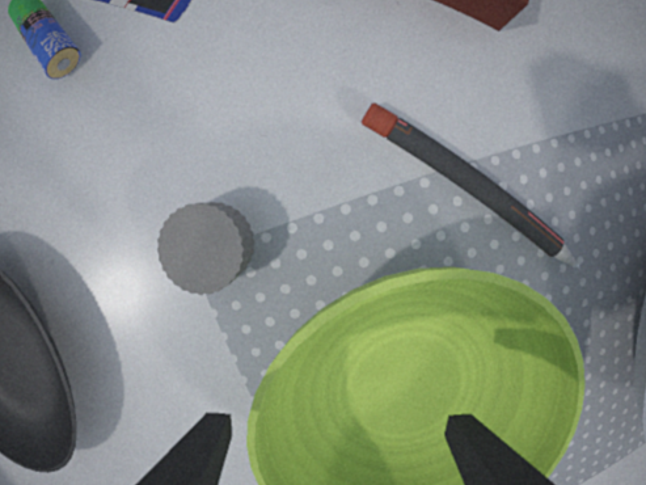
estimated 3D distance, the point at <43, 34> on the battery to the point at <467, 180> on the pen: 214 mm
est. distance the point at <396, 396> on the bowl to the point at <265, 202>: 108 mm
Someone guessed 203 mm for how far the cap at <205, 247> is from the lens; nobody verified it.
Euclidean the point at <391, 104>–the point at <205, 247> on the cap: 97 mm
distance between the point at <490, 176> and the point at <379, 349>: 93 mm
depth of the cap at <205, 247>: 133 mm
